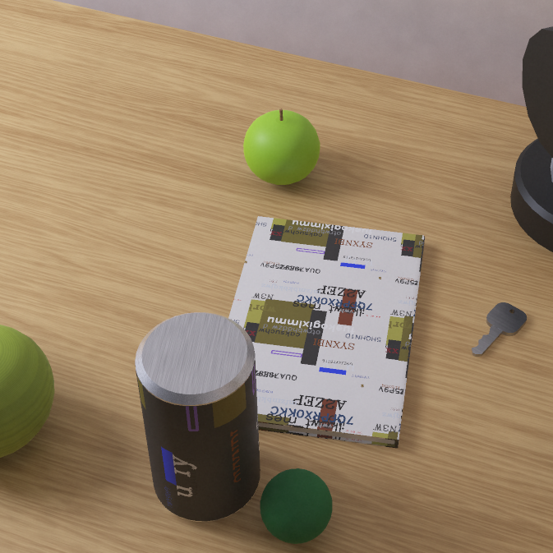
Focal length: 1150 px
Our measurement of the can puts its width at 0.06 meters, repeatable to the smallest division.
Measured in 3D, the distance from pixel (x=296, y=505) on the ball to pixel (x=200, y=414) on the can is 0.08 meters.
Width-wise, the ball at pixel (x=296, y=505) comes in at 0.04 meters.
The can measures 0.06 meters across.
